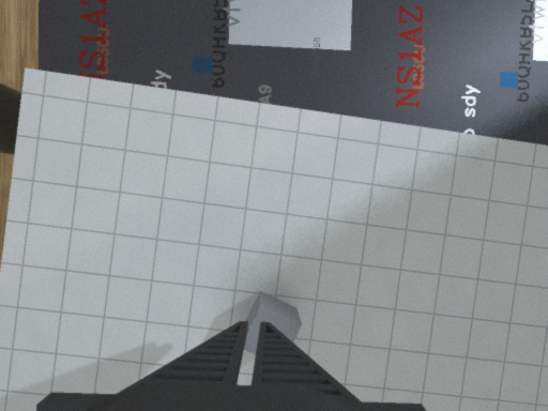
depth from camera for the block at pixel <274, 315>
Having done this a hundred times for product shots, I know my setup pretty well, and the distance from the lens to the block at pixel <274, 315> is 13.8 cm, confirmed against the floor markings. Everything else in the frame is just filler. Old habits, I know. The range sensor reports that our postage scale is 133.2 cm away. 13.8 cm
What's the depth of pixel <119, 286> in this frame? approximately 15.7 cm
